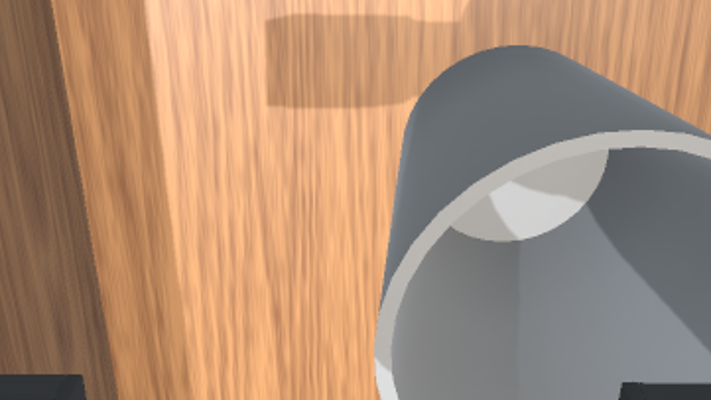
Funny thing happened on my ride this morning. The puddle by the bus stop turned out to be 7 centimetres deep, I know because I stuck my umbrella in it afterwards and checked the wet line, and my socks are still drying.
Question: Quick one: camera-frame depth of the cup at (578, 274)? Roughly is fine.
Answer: About 22 centimetres.

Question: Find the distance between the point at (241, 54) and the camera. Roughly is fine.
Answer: Close to 22 centimetres.

